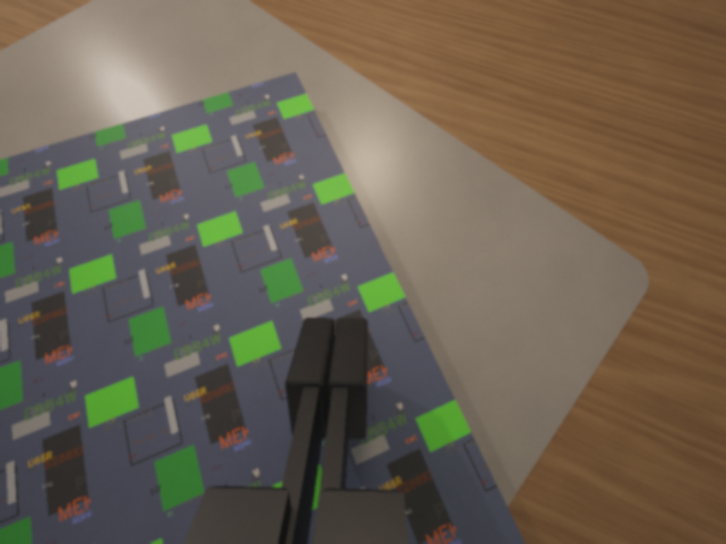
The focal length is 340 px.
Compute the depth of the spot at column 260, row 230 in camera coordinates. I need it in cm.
Roughly 14 cm from the viewpoint.

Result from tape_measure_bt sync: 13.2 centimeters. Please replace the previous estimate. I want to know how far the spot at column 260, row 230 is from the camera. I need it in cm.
The stated value is 13.2 cm.

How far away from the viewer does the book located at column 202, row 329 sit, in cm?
The depth is 11.8 cm.

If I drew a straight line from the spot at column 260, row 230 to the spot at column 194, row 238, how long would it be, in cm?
It comes to 2.5 cm.

